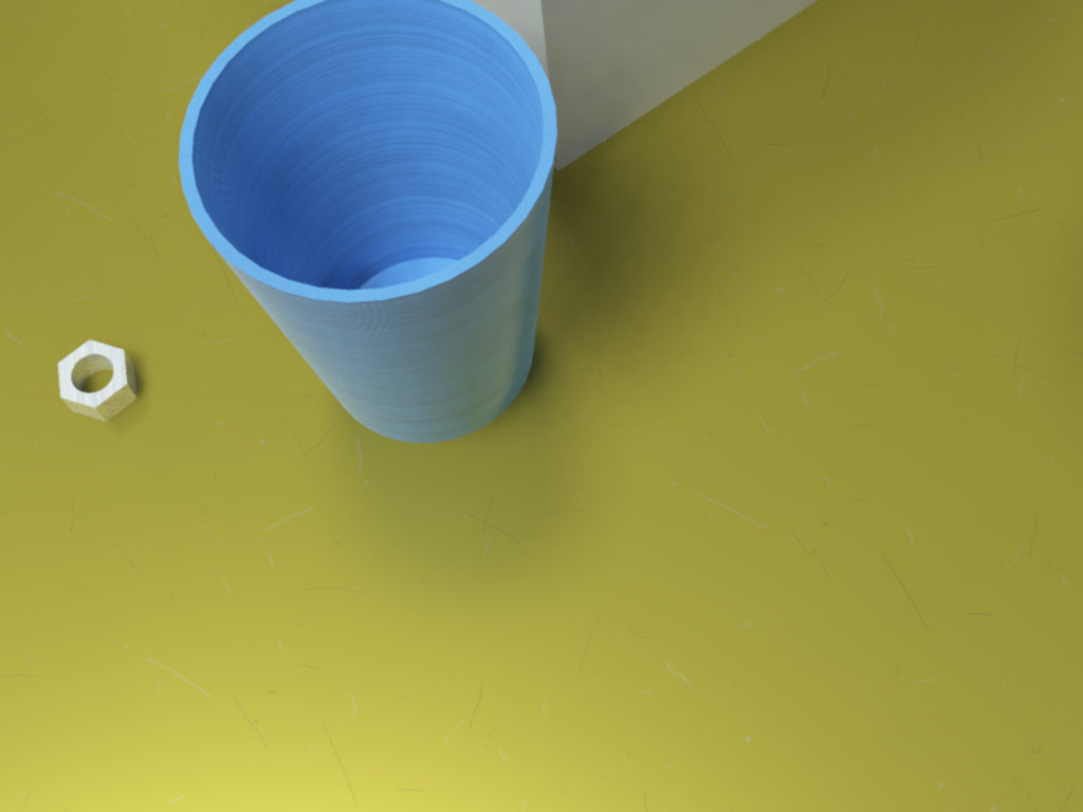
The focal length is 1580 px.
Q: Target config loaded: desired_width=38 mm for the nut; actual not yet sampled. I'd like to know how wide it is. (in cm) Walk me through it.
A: Distance ≈ 45.3 cm
Edges: (67, 403), (129, 357)
Size in pixels = √((129 - 67)² + (403 - 357)²) = 77 px
Real size = distance × size in pixels / focal length = 45.3 × 77 / 1580 = 2.2 cm
